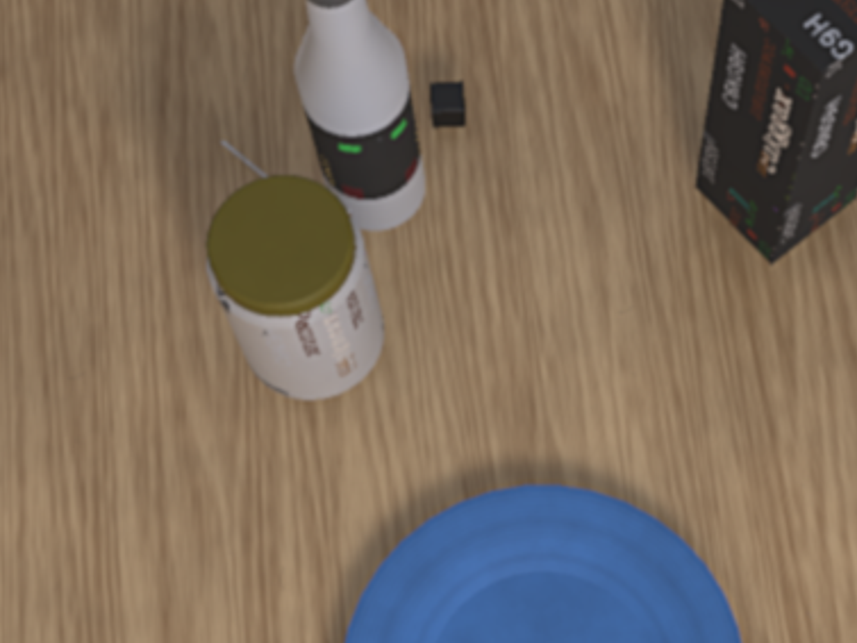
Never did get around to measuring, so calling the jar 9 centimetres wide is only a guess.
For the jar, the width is 8 centimetres.
